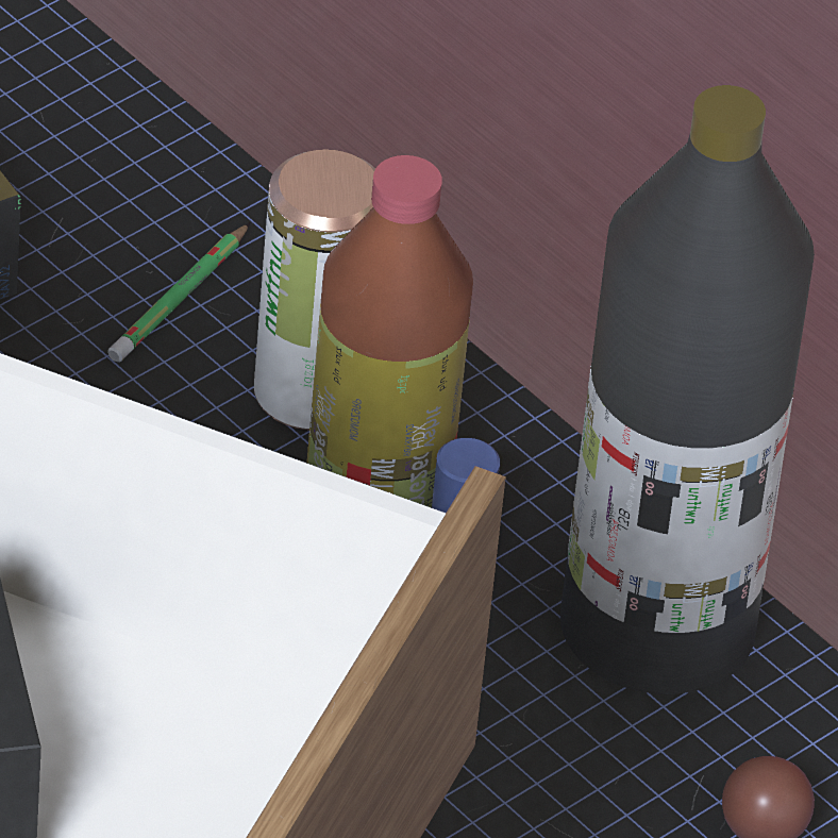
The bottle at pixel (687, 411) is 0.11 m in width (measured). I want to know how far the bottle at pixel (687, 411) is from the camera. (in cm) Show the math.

Real size: about 11.0 cm (given)
Edges: (590, 375), (791, 403)
Size in pixels = sqrt((791 - 590)^2 + (403 - 375)^2) = 203 px
Focal length: about 6850 px
Distance from the camera = focal length * real size / size in pixels = 6850 * 11.0 / 203 = 371.2 cm
